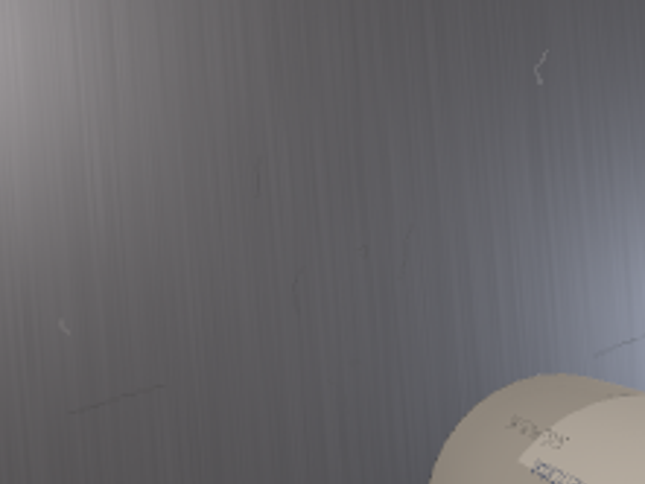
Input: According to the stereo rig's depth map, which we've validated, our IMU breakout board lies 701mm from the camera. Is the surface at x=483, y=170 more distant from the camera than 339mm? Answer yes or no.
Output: No
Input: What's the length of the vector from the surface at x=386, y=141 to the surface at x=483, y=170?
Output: 25mm
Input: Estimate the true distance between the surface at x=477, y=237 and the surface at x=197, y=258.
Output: 68mm
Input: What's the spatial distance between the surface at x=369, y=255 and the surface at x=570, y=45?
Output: 74mm
